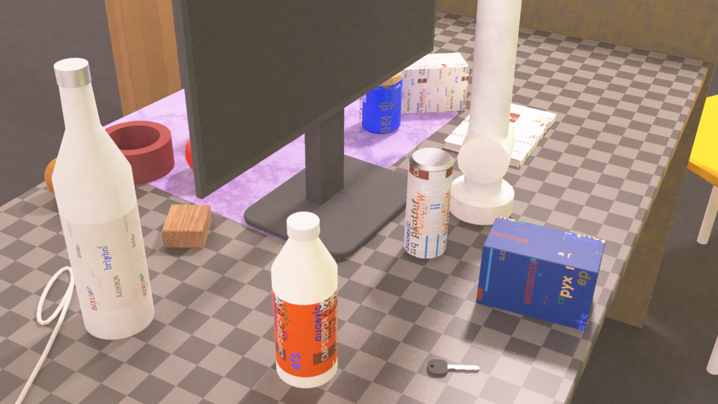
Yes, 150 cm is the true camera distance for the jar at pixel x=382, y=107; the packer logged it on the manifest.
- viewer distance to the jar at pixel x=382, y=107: 150 cm
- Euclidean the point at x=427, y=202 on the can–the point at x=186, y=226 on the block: 37 cm
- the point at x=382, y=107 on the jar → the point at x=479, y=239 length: 38 cm
